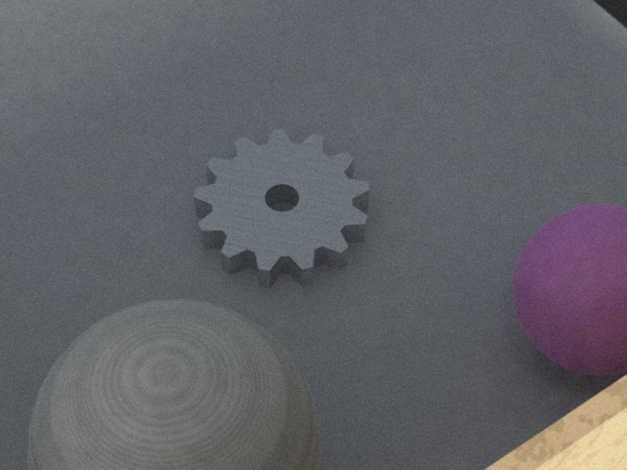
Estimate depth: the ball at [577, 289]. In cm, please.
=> About 36cm.
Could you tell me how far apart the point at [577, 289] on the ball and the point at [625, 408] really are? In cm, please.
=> About 11cm.
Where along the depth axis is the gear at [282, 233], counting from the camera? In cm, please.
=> About 40cm.
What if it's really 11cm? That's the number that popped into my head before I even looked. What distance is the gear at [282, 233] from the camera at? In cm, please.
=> About 40cm.
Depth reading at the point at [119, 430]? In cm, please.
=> About 31cm.
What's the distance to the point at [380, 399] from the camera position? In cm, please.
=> About 39cm.
